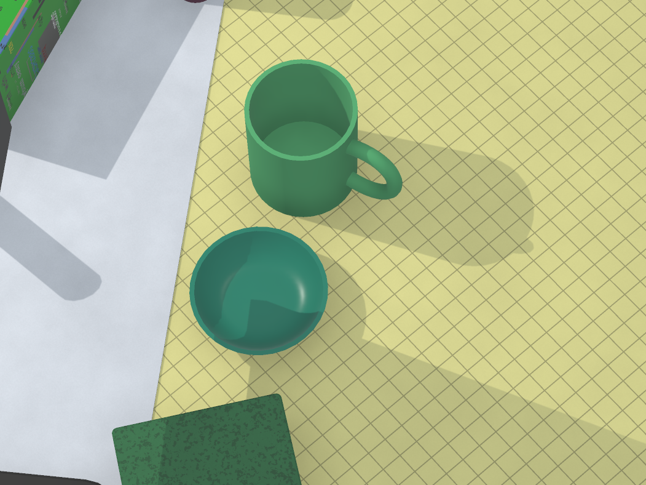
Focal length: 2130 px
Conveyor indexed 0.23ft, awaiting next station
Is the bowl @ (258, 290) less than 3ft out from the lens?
no
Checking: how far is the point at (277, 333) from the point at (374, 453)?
0.3ft
